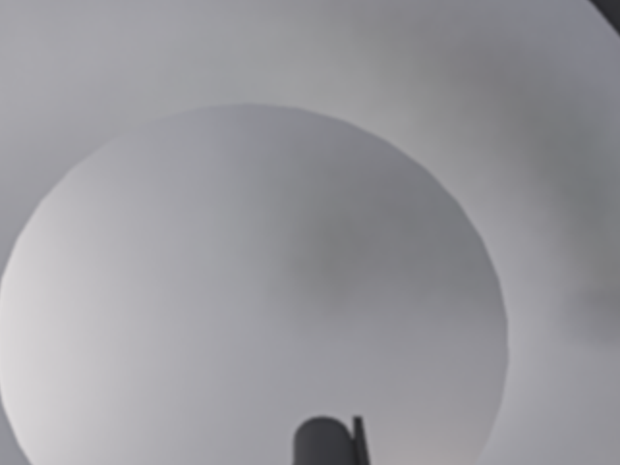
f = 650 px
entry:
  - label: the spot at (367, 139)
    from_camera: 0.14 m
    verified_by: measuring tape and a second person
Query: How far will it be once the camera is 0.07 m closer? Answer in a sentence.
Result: It works out to 0.07 m.
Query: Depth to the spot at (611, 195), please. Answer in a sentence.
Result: That's 0.136 m.
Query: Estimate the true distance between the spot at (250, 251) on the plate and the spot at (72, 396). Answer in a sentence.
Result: I get 0.055 m.
